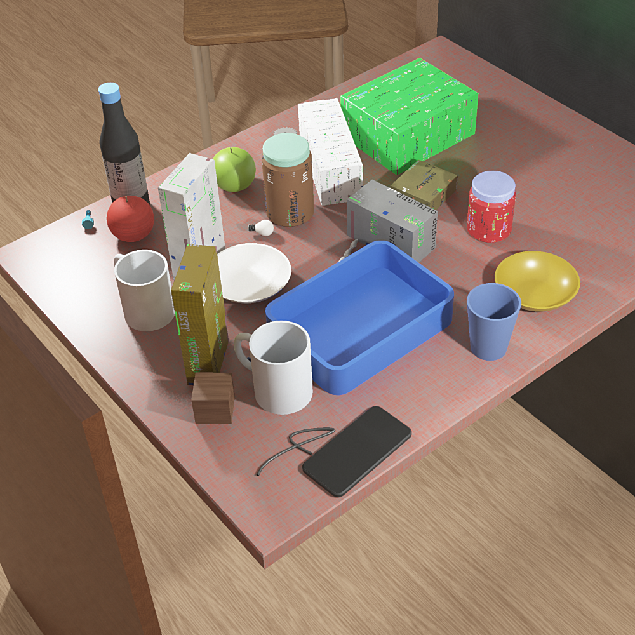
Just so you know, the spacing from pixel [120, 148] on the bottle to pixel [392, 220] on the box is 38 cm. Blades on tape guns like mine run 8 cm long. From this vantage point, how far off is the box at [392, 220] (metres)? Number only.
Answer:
1.44
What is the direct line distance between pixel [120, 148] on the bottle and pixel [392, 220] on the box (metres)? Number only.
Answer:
0.38
